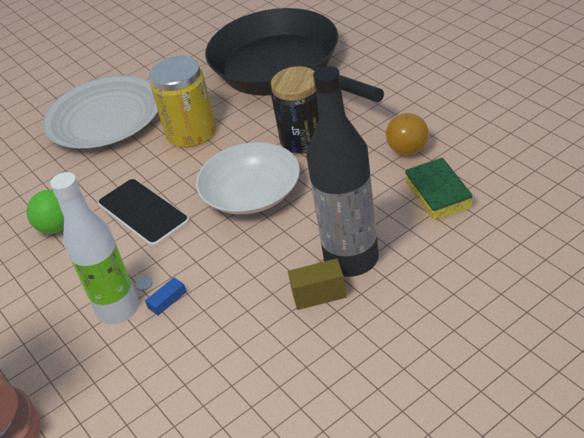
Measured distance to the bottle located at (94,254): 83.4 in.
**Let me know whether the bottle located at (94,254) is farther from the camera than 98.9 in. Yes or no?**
no

